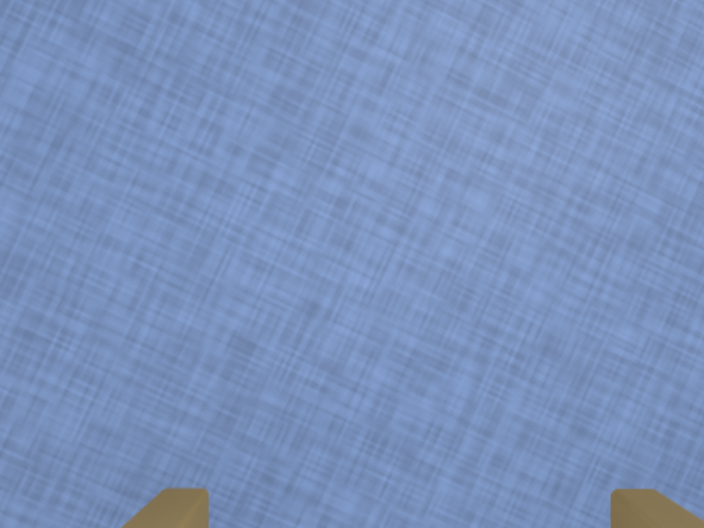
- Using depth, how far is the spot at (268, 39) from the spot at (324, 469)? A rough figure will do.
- 9 centimetres
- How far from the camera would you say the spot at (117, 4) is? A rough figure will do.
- 11 centimetres
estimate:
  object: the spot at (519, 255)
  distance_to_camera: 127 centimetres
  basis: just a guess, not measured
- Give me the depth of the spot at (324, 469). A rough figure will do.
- 11 centimetres
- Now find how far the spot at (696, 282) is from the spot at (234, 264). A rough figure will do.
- 10 centimetres
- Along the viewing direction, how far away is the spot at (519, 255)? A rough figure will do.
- 11 centimetres
